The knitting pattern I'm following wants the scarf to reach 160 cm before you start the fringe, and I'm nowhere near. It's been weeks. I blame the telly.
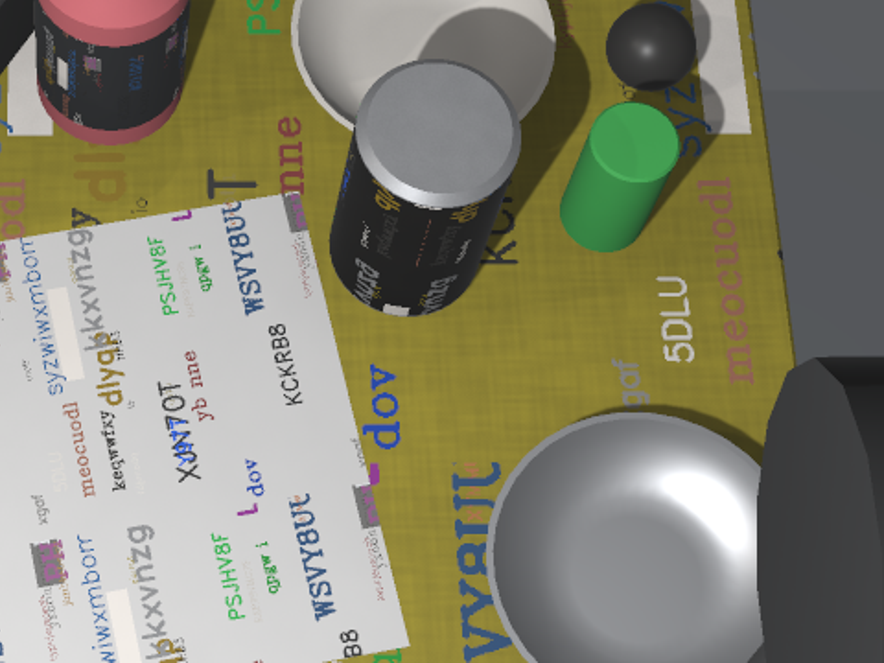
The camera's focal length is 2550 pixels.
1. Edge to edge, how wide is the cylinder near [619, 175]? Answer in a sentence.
Width-wise, the cylinder near [619, 175] comes in at 3.7 cm.
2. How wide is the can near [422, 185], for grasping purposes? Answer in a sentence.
The physical width of the can near [422, 185] comes out to 6.3 cm.
